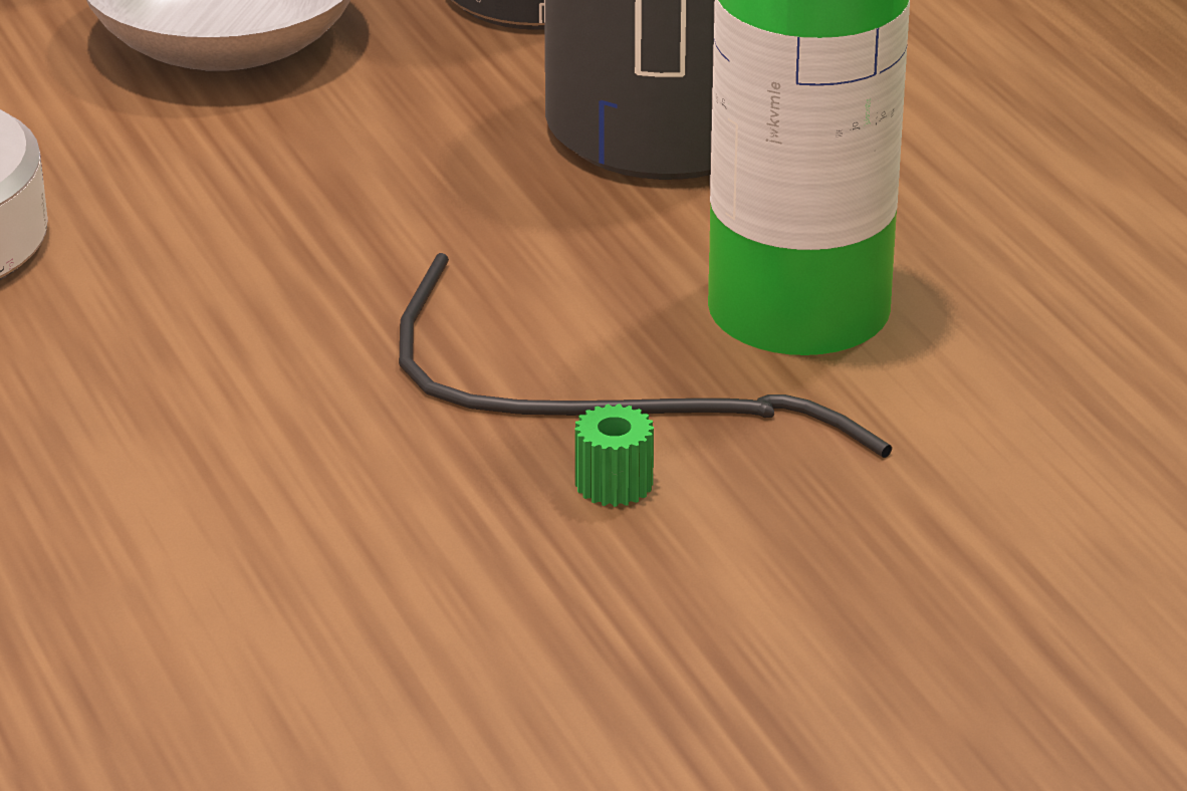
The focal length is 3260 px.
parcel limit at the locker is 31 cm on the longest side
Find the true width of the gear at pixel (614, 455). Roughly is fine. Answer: 2 cm.
